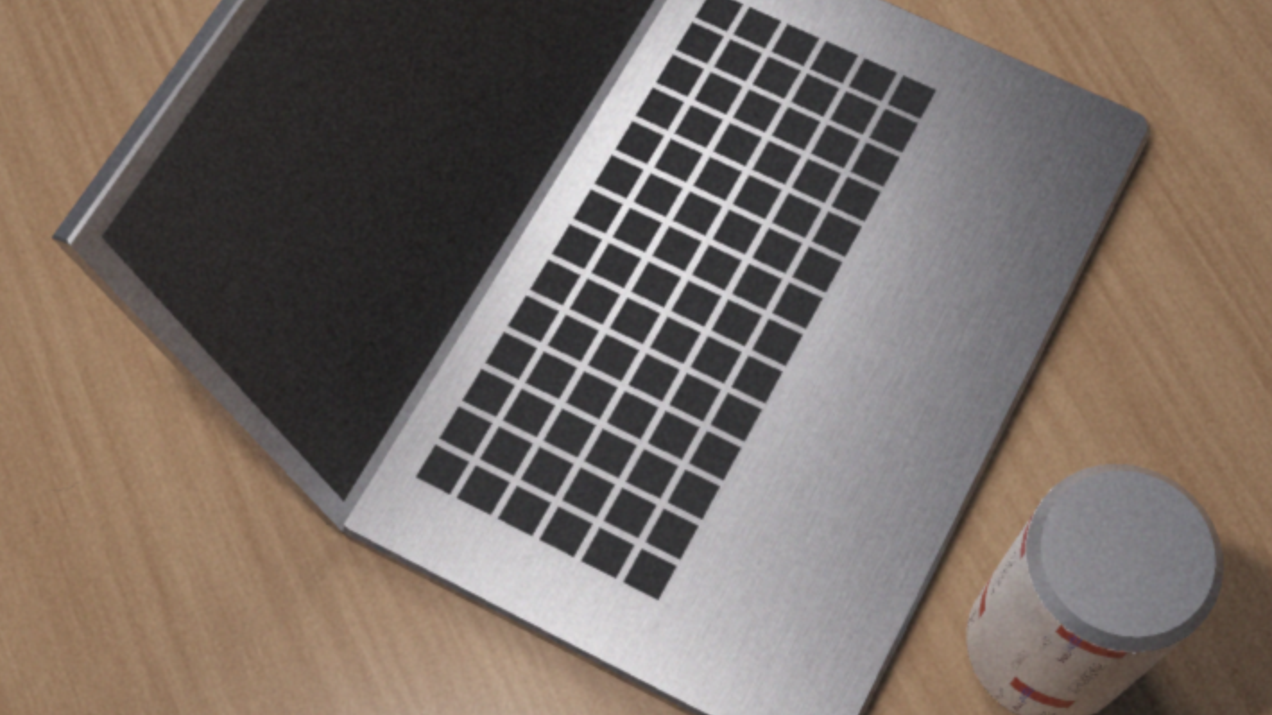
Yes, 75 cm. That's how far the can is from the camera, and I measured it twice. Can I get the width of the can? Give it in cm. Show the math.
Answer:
Depth ≈ 75.0 cm, as given
Edges: (1023, 527), (1156, 660)
Size in the image = √((1156 − 1023)² + (660 − 527)²) = 188 px
Focal length ≈ 1720 px
Real size = depth × size in the image ÷ focal length = 75.0 × 188 ÷ 1720 = 8.2 cm
